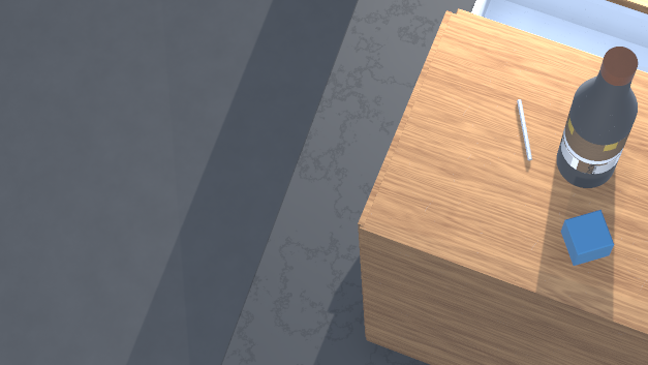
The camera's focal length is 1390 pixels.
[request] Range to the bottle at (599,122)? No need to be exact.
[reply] 1.2 metres.
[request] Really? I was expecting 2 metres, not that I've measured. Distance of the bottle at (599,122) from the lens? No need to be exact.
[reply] 1.2 metres.
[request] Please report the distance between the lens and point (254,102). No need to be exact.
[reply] 2.7 metres.
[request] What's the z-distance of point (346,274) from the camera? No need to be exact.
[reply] 1.8 metres.
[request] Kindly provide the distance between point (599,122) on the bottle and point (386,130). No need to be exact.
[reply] 0.7 metres.
